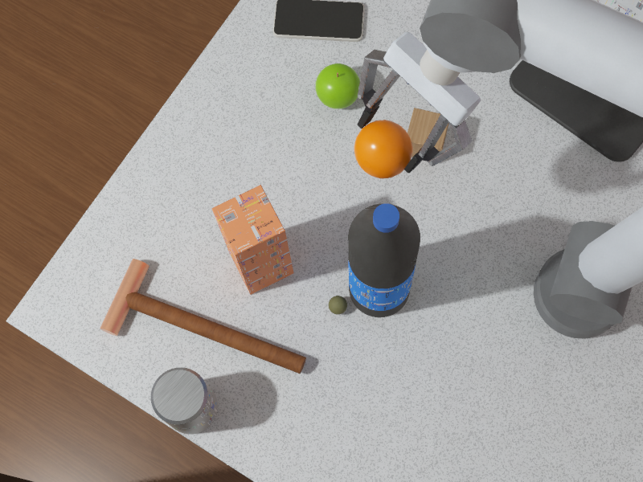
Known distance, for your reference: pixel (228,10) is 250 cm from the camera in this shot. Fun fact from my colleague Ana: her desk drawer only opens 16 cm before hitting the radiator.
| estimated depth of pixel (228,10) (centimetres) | 250 |
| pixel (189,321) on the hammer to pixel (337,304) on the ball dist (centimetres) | 20.3 |
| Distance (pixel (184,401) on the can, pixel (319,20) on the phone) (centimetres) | 62.2 |
